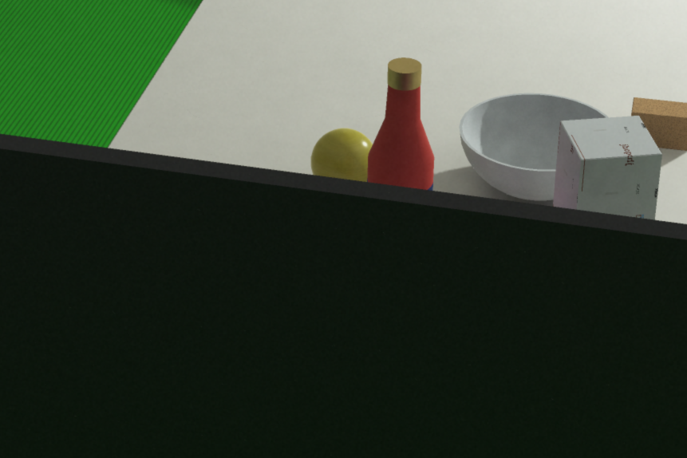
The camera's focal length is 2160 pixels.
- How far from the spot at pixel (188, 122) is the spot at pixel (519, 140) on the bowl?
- It comes to 0.35 m.
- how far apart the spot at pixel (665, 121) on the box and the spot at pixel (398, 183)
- Straight line: 0.42 m.
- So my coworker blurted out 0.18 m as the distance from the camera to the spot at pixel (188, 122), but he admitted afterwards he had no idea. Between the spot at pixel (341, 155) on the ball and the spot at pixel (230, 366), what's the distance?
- That's roughly 0.58 m.
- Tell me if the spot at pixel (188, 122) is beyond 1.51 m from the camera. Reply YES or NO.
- YES
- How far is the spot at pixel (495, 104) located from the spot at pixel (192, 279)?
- Looks like 0.74 m.
